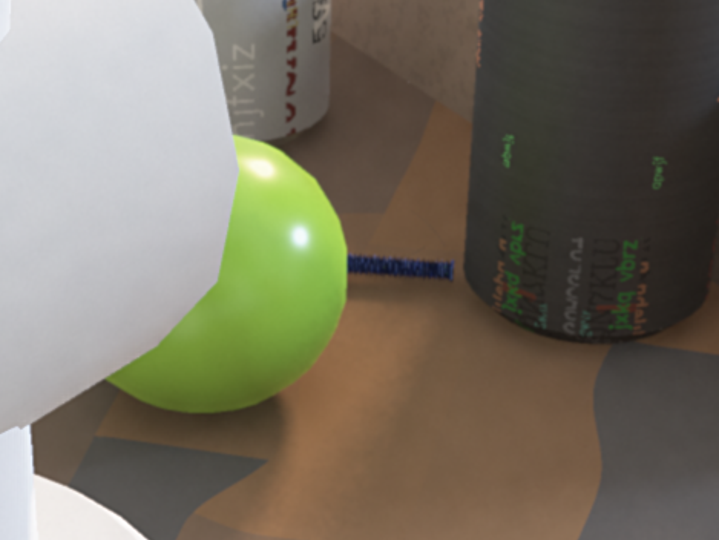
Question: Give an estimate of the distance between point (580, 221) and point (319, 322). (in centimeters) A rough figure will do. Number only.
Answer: 7

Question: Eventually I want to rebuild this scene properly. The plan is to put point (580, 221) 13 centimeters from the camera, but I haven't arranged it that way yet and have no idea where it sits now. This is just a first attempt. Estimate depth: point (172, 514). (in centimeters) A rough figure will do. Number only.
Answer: 41

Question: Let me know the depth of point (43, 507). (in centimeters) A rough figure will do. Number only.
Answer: 35

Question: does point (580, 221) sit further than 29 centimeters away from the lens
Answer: Yes

